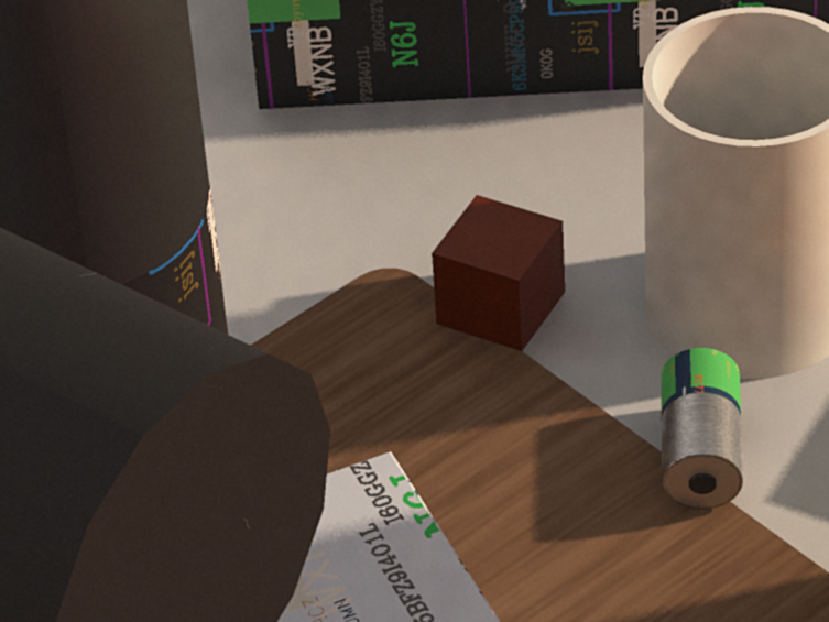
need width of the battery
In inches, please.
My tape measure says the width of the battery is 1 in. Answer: 1 in
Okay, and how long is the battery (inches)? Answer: approximately 2.2 in
